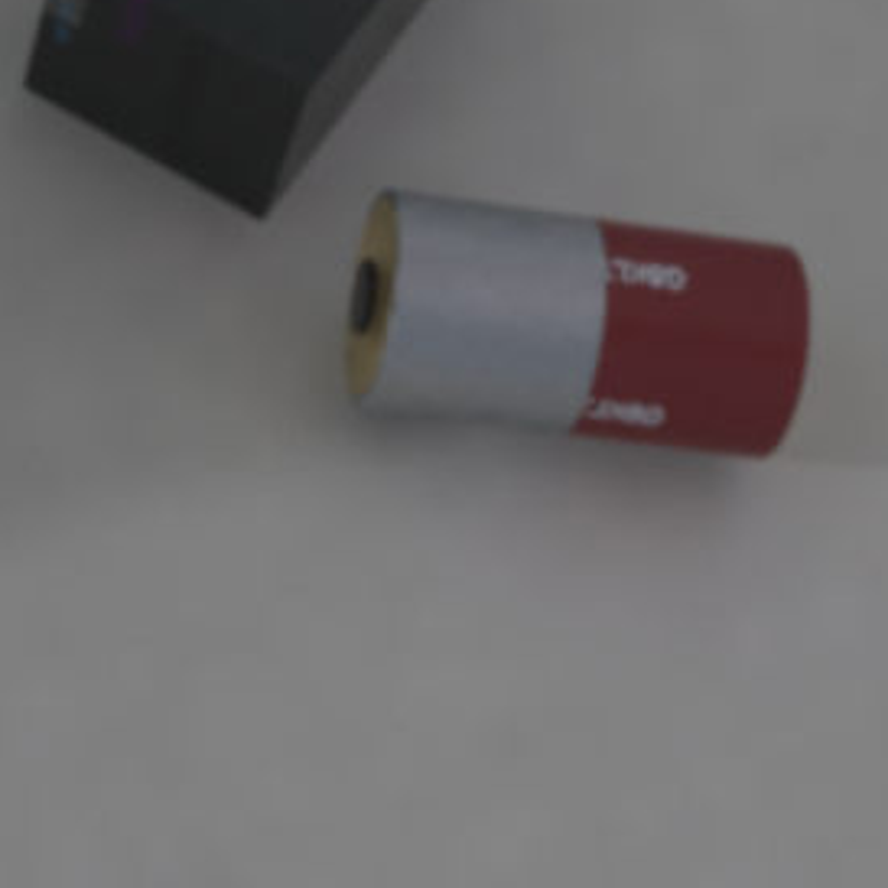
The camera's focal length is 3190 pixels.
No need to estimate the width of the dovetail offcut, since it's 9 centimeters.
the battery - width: 2.5 centimeters.
